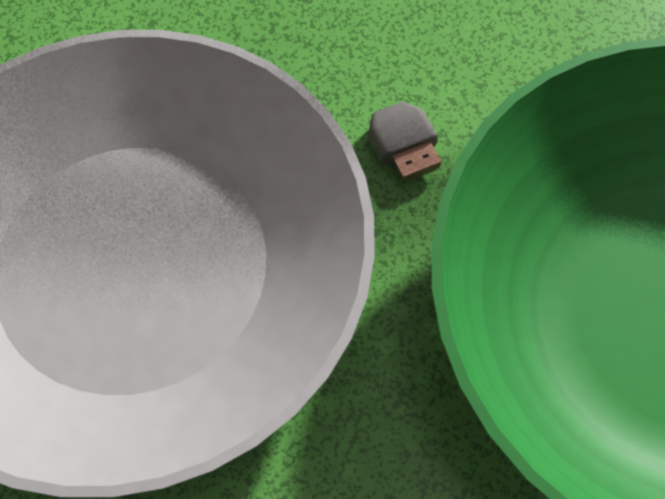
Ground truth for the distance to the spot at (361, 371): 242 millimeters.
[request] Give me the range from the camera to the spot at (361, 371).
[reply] 242 millimeters
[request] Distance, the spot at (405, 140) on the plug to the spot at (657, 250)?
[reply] 75 millimeters
